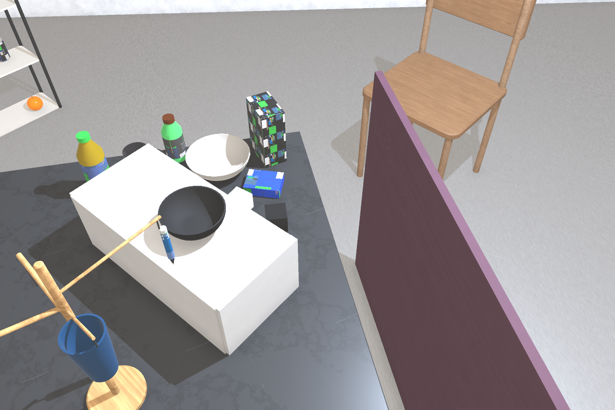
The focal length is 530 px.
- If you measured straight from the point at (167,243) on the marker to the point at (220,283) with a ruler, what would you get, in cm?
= 15.5
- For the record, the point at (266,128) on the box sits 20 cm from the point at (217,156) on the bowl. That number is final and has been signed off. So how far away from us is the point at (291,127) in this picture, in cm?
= 277.5
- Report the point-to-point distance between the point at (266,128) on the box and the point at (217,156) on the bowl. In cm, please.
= 20
